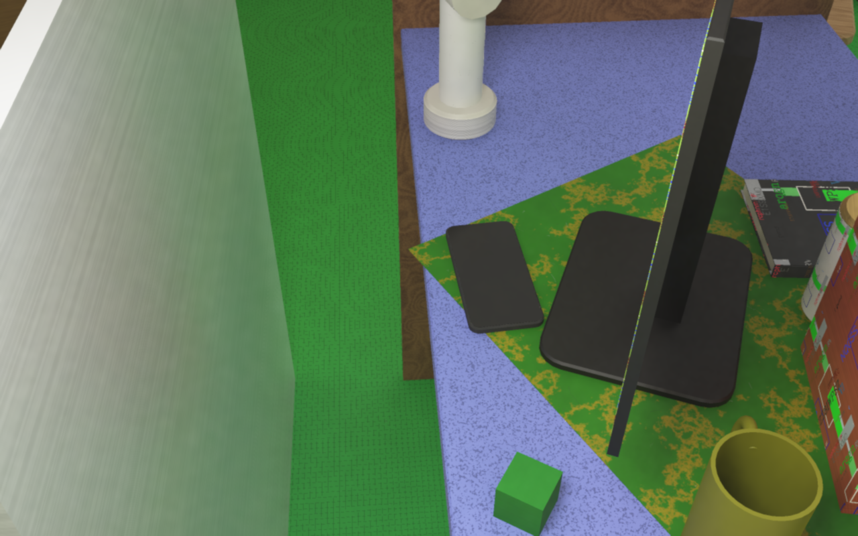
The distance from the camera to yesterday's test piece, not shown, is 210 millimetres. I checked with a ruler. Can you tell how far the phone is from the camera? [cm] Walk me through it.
Real size ≈ 7.1 cm
Endpoints: (458, 285), (527, 268)
Apparent size = √((527 - 458)² + (285 - 268)²) = 71 px
Focal length ≈ 890 px
Depth = focal length · real size / apparent size = 890 · 7.1 / 71 = 89.0 cm
